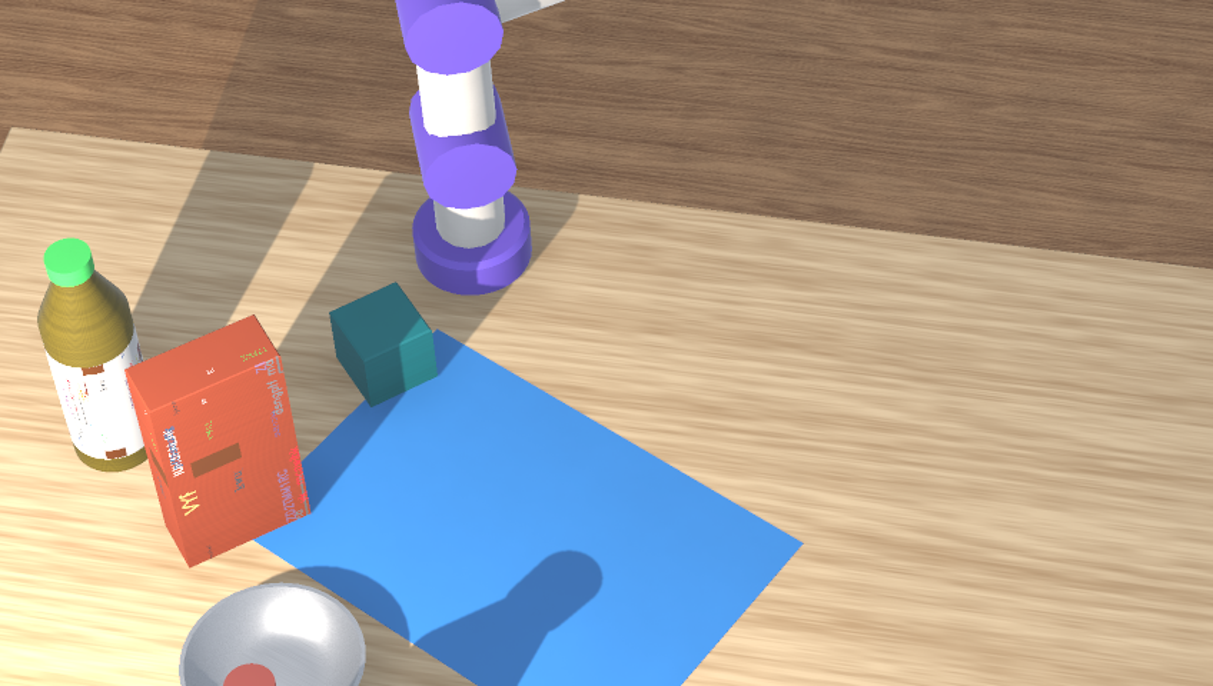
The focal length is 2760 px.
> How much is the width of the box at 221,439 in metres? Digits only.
0.09
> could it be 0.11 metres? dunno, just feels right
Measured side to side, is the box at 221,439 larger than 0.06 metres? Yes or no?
Yes
